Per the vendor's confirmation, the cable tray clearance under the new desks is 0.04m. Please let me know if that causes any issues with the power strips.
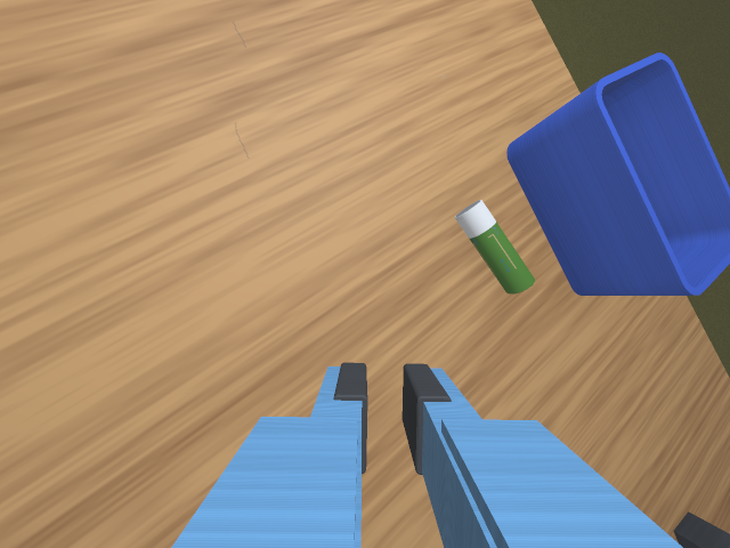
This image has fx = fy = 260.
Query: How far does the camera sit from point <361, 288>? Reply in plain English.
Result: It's roughly 0.168m from the lens.
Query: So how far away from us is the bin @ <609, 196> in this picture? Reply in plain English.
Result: Looks like 0.166m.
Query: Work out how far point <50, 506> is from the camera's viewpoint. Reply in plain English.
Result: I'd say 0.118m.
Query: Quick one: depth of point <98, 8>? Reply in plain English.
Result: Close to 0.141m.
